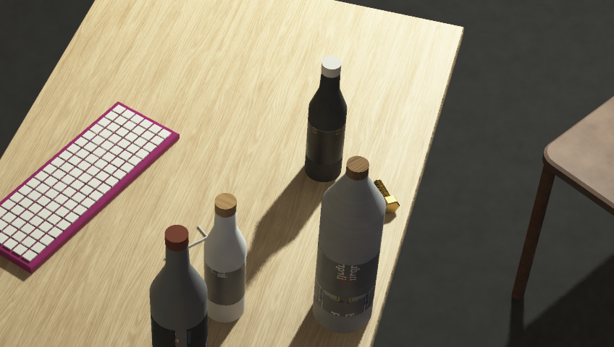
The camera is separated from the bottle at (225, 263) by 1.92 m.
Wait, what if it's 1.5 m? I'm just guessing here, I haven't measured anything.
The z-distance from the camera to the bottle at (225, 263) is 1.92 m.
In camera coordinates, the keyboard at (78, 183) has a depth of 2.17 m.
